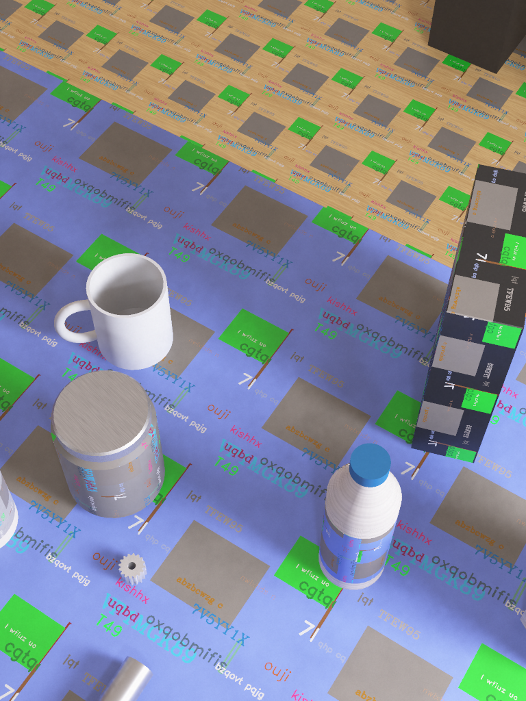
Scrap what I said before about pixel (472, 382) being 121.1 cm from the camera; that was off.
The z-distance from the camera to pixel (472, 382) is 88.6 cm.
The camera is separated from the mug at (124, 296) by 106.7 cm.
